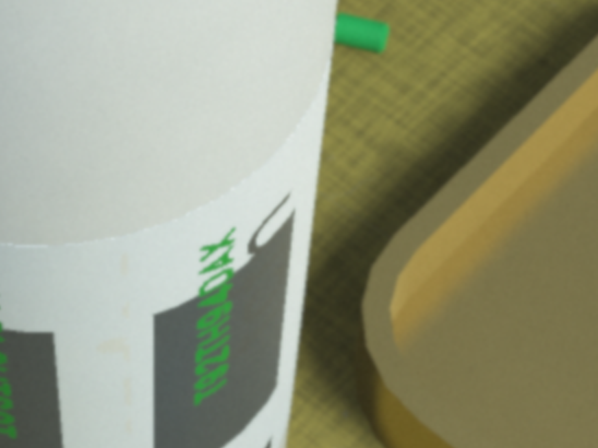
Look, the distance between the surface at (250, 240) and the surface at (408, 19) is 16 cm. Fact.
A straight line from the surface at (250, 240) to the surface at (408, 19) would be 16 cm long.
